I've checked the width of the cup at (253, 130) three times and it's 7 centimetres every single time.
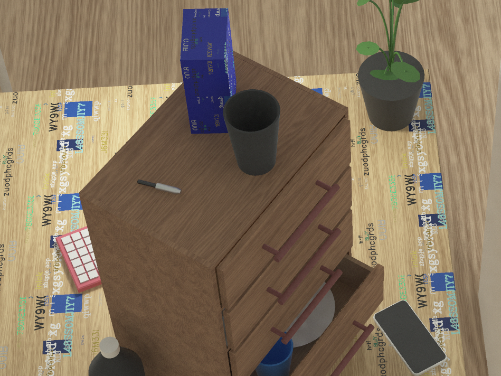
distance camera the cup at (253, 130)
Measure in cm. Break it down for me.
Physical span = 7.0 cm (as stated)
Edge pixels: (230, 139), (278, 124)
Span in the image = √((278 − 230)² + (139 − 124)²) = 50 px
Focal length ≈ 1550 px
Distance = focal length × physical span ÷ span in the image = 1550 × 7.0 ÷ 50 = 217.0 cm
